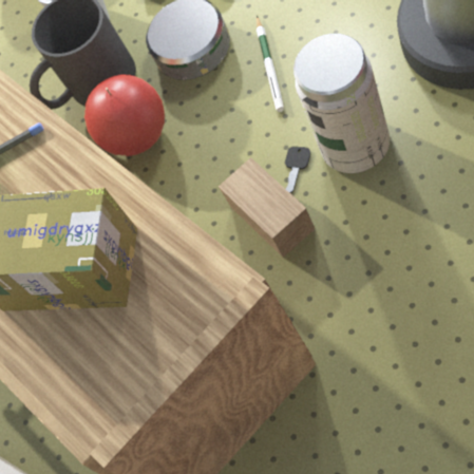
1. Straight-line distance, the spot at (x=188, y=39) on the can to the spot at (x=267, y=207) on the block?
23cm
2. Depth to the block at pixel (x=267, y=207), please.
91cm
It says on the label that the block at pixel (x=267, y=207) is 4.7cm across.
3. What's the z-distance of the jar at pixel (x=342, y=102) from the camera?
84.6cm
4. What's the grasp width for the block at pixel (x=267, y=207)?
4.7cm
